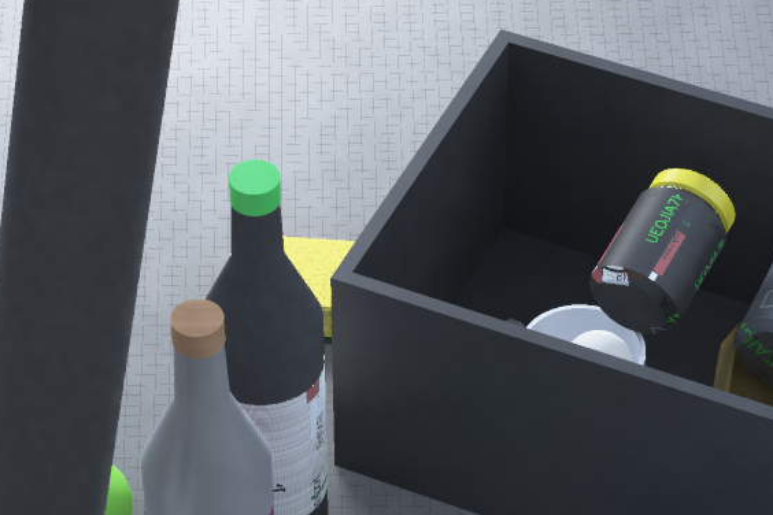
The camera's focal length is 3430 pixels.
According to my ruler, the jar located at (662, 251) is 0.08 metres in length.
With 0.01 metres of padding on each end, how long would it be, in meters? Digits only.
0.1
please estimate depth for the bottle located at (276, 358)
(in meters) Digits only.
1.54
